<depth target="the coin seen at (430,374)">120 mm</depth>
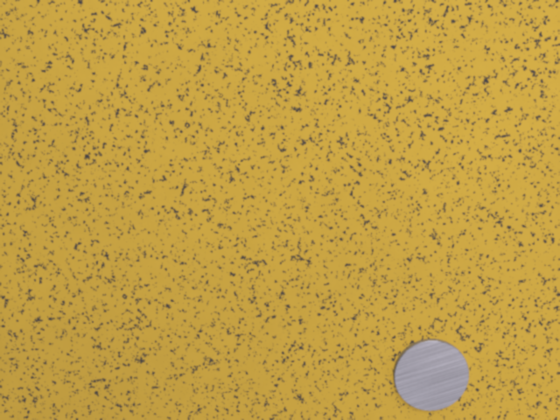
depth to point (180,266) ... 118 mm
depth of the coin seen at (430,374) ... 120 mm
